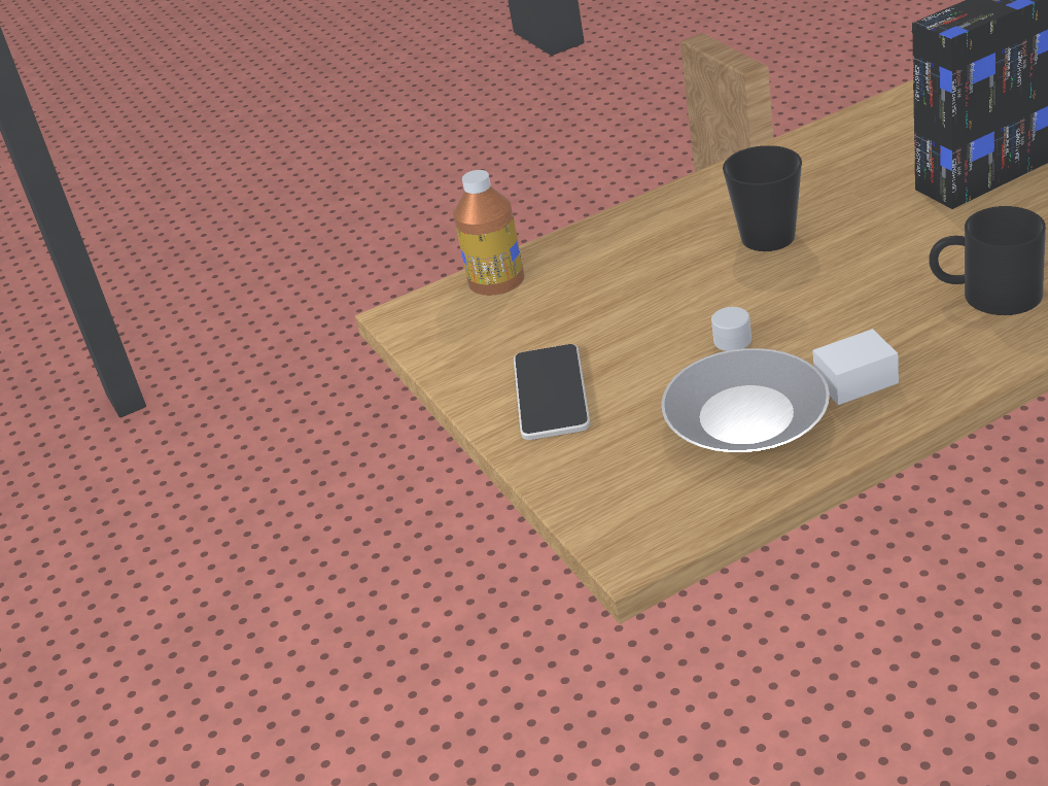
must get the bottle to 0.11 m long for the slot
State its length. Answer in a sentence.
That's around 0.15 m.
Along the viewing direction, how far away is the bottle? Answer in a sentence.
The depth is 1.69 m.
